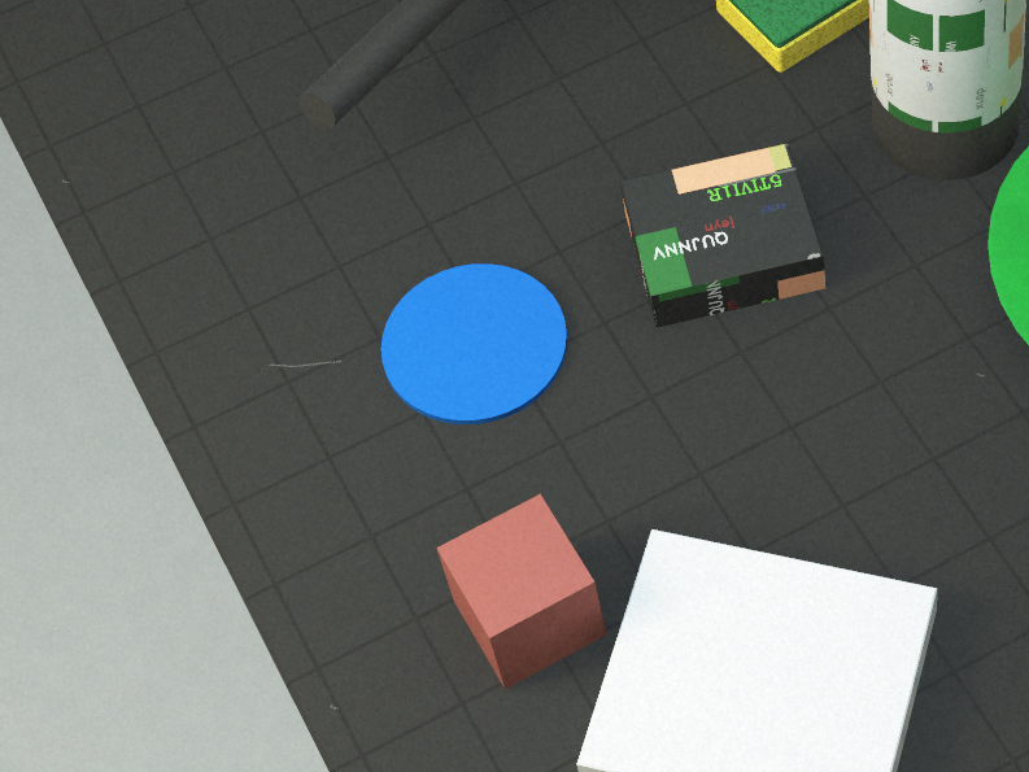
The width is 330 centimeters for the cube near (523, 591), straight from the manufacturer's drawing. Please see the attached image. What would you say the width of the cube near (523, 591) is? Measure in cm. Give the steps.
330 centimeters can't be right, so I'll go by the picture.
Depth ≈ 115.9 cm
Opposite edges: (466, 621), (580, 559)
Apparent size = √((580 − 466)² + (621 − 559)²) = 130 px
Focal length ≈ 2630 px
True size = depth × apparent size ÷ focal length = 115.9 × 130 ÷ 2630 = 5.7 cm
